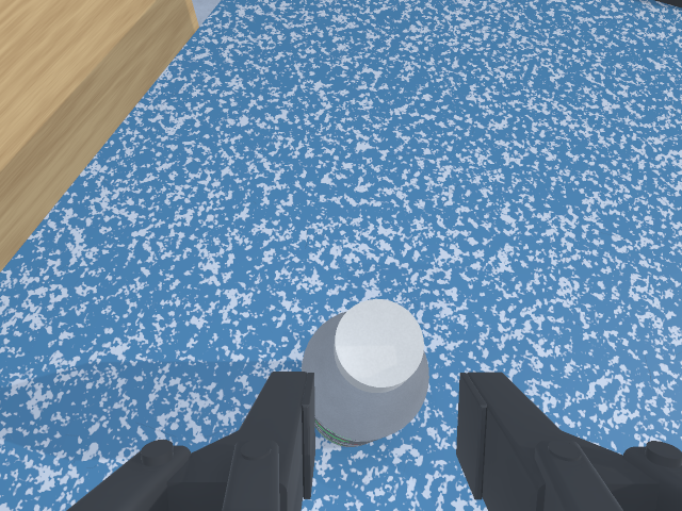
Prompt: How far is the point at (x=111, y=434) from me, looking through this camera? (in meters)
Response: 0.287 metres

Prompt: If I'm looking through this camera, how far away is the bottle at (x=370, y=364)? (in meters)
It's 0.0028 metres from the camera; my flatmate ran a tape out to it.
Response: 0.0028 metres can't be right. It looks like about 0.144 metres.

